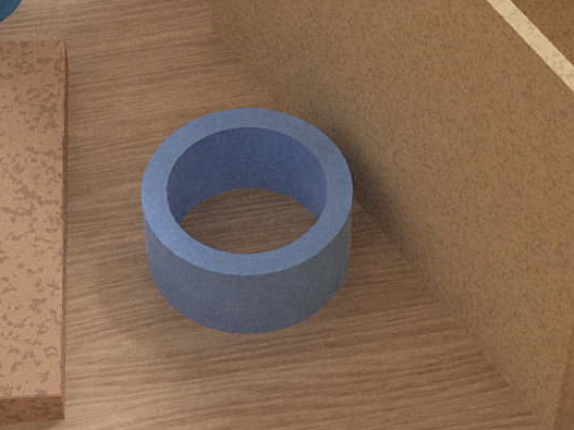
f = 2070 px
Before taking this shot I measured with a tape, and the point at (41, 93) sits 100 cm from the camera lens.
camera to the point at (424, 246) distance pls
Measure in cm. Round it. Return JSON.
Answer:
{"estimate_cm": 94}
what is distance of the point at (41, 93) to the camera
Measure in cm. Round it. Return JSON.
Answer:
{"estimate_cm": 100}
